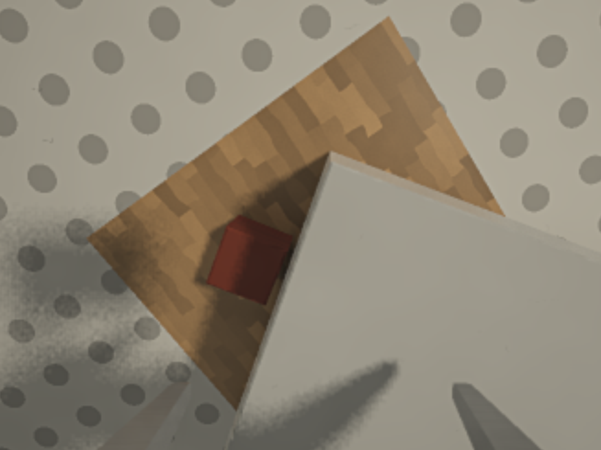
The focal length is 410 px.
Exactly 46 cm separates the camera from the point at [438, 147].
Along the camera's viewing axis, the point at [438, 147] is 46 cm out.
